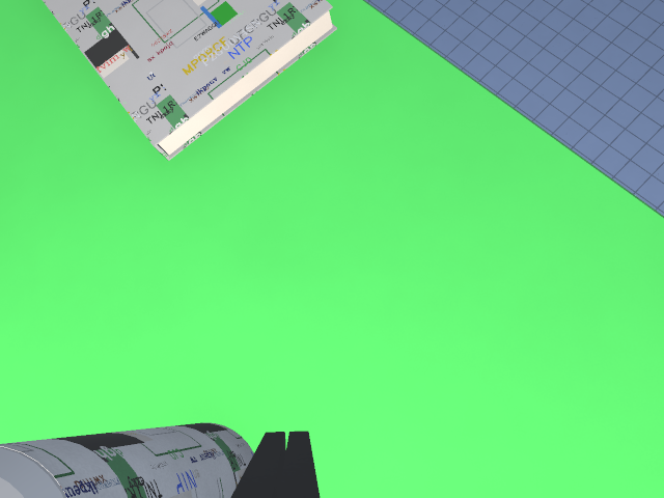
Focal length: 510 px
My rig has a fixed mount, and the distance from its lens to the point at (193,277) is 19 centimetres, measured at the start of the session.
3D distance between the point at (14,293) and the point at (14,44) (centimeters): 12.1
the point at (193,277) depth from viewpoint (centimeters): 19
